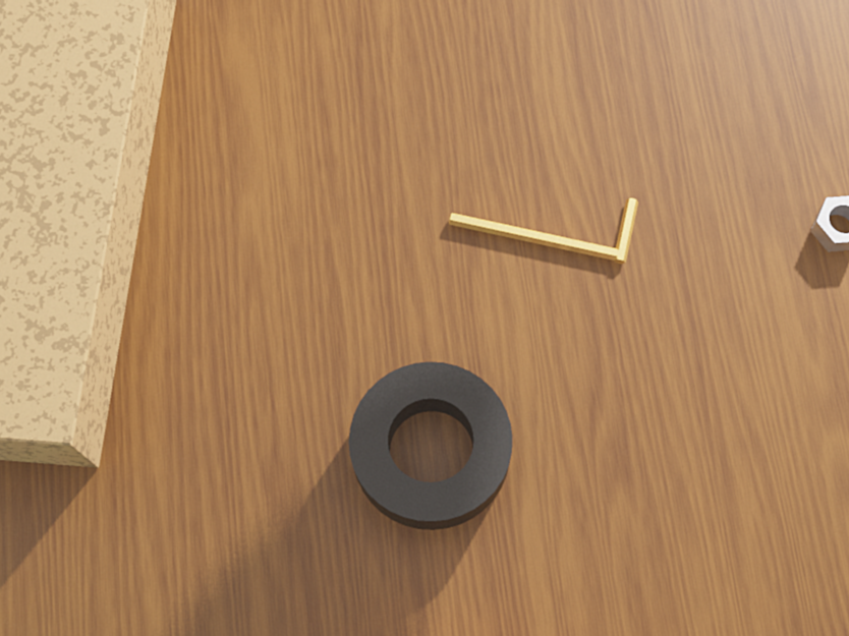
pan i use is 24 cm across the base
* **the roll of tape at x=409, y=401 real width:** 6 cm
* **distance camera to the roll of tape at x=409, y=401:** 48.1 cm
